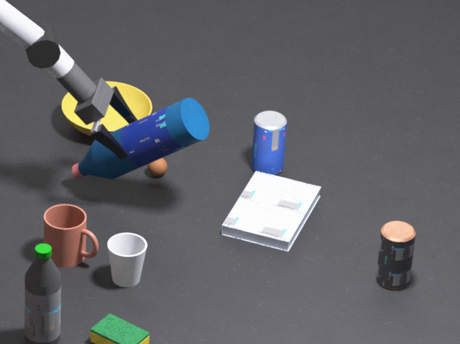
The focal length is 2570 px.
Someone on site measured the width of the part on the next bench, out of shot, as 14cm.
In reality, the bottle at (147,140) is 9cm wide.
